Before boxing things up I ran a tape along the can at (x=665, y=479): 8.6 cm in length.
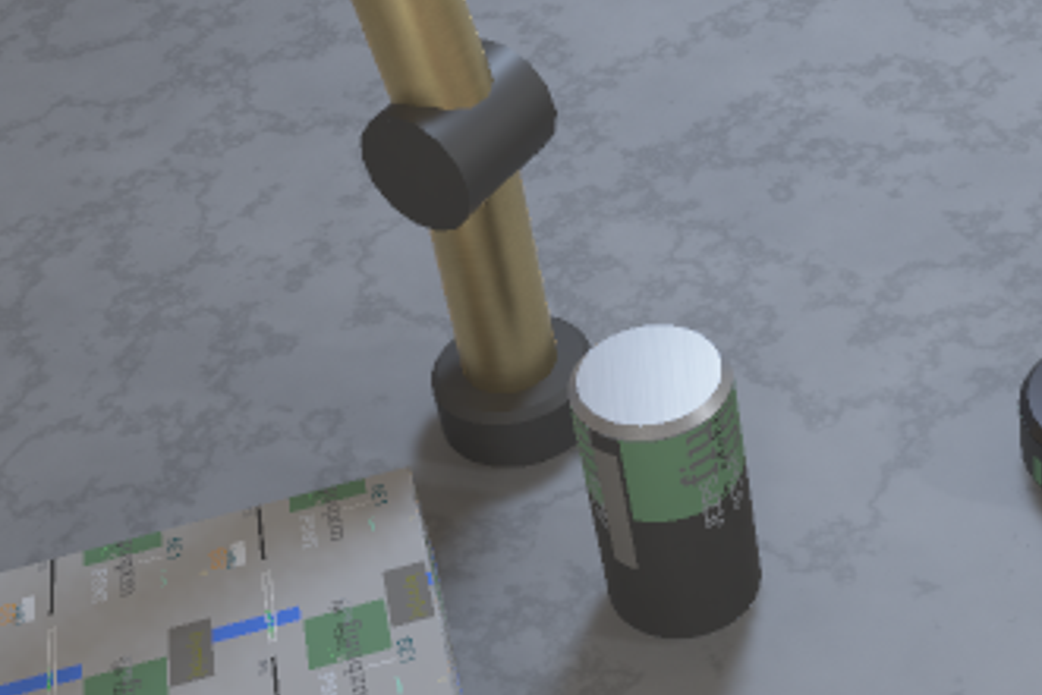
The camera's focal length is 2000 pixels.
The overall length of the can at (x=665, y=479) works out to 8.6 cm.
